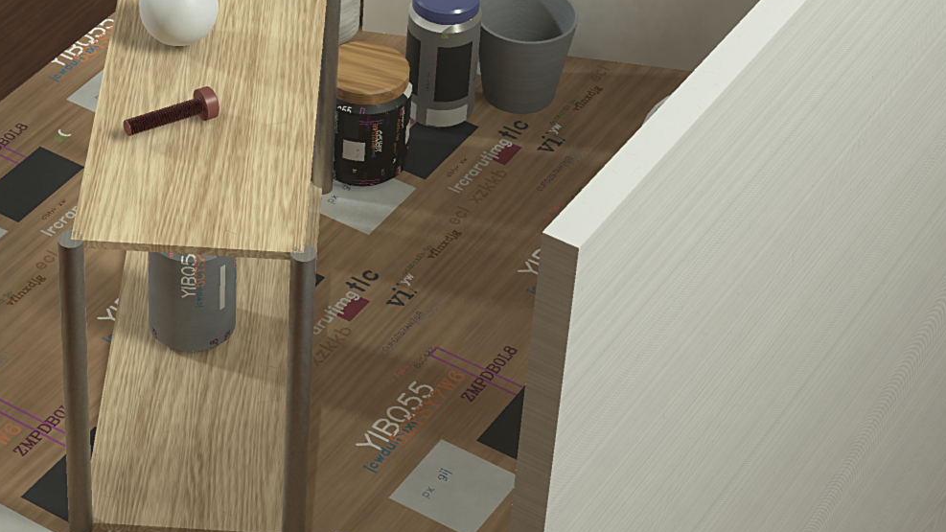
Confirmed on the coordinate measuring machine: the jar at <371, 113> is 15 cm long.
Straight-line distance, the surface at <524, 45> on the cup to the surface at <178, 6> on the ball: 59 cm.
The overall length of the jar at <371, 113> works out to 15 cm.
